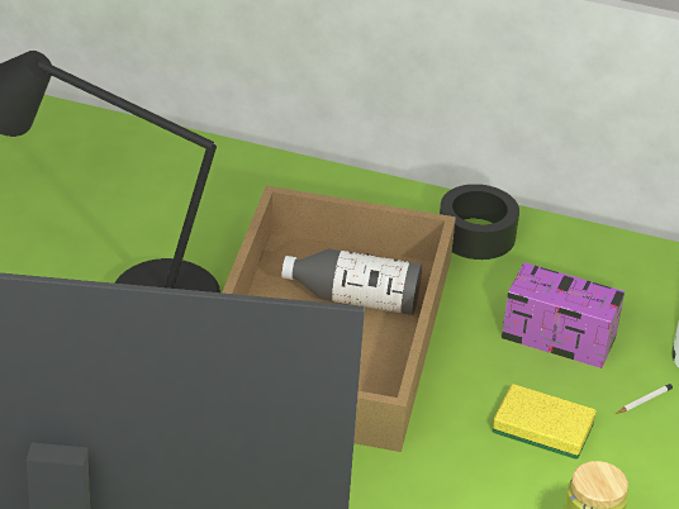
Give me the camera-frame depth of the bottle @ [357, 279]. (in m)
2.37
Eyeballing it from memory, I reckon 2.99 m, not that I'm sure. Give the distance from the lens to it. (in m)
2.37
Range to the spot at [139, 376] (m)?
1.73
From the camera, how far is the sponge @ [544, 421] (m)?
2.23
